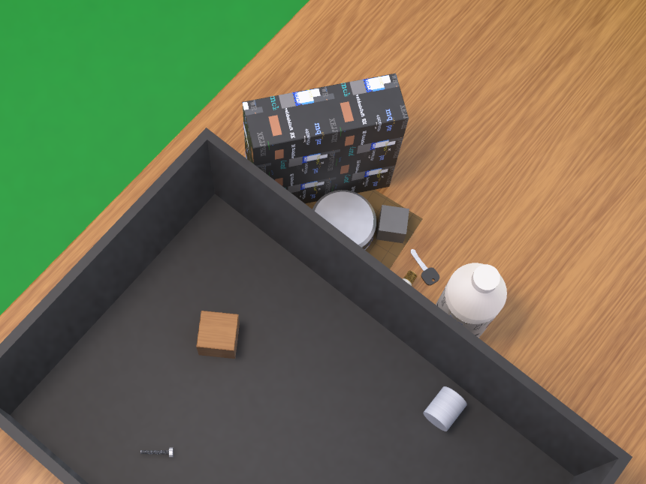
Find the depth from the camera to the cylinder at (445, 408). approximately 1.224 m
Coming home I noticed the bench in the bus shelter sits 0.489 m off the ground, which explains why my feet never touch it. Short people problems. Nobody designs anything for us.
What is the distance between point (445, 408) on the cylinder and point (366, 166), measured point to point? approximately 0.312 m
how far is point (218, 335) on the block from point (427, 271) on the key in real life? approximately 0.285 m
